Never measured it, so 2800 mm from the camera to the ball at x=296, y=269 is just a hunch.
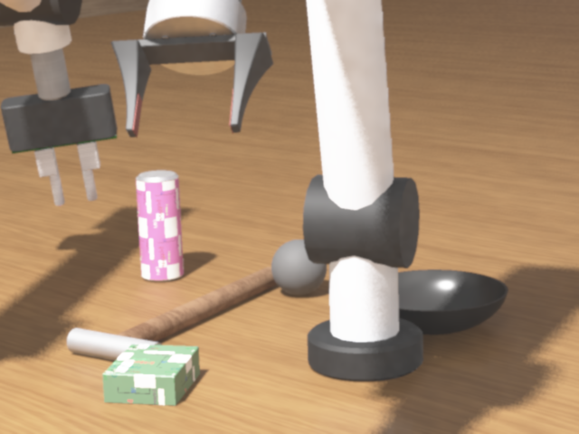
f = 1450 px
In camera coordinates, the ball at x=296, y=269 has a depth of 1708 mm.
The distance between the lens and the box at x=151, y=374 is 1394 mm.
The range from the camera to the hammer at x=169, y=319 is 1594 mm.
